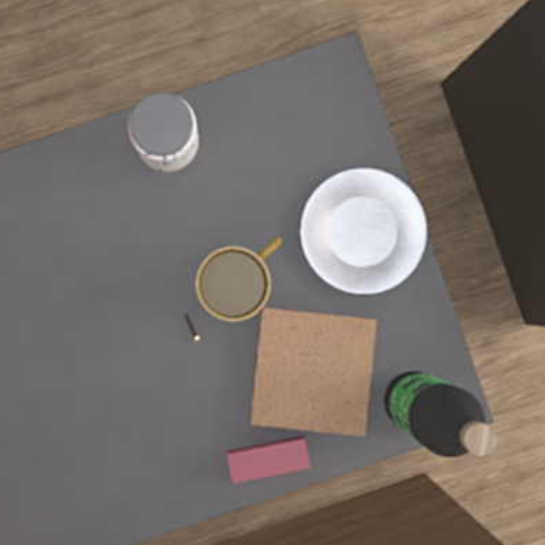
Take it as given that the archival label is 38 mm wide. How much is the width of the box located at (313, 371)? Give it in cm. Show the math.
Depth ≈ 114.5 cm
Edges: (256, 366), (370, 377)
Size in the image = √((370 − 256)² + (377 − 366)²) = 115 px
Focal length ≈ 920 px
Physical size = depth × size in the image ÷ focal length = 114.5 × 115 ÷ 920 = 14.3 cm
